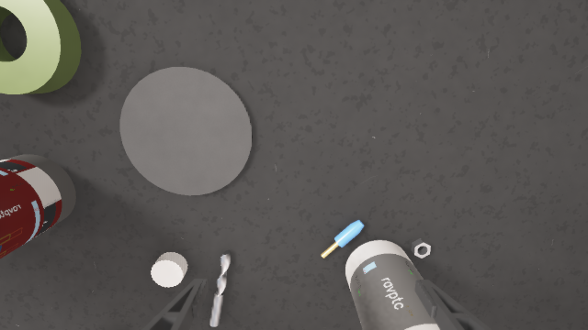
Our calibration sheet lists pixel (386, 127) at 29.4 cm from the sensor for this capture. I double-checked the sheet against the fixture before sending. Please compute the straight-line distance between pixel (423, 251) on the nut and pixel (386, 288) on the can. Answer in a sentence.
The straight-line distance between pixel (423, 251) on the nut and pixel (386, 288) on the can is 10.1 cm.
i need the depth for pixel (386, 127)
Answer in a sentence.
Pixel (386, 127) has a depth from the camera of 29.4 cm.
